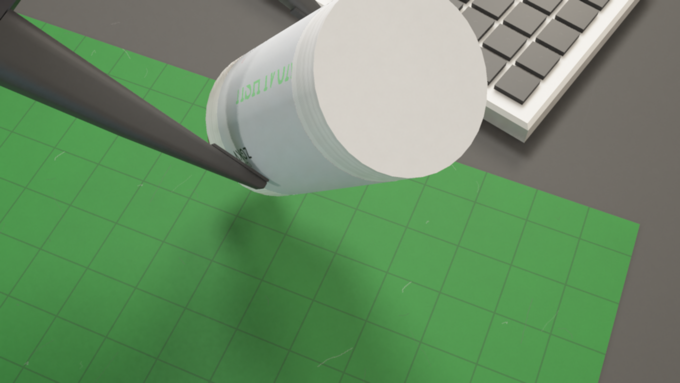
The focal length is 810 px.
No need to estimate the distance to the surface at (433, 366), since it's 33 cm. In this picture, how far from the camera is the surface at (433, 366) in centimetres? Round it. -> 33 cm.
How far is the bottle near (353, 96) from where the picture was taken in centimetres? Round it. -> 22 cm.
